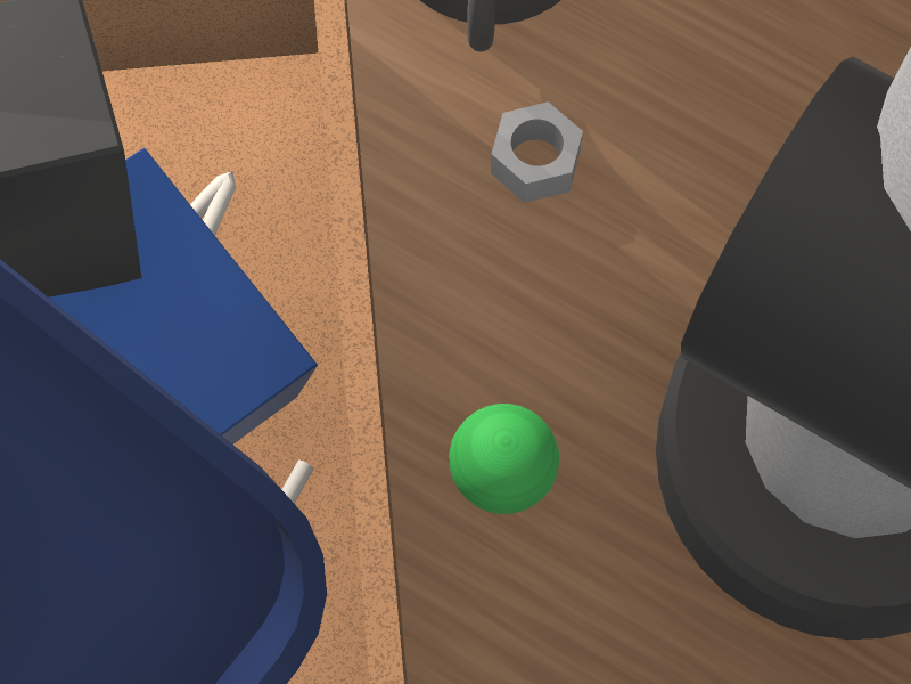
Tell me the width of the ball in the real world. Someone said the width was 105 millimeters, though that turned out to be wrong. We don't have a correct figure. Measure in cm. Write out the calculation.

Distance from the camera ≈ 69.7 cm
Edges: (450, 458), (558, 458)
Span in pixels = 558 − 450 = 108 px
Focal length ≈ 1950 px
True span = distance from the camera × span in pixels / focal length = 69.7 × 108 / 1950 = 3.9 cm
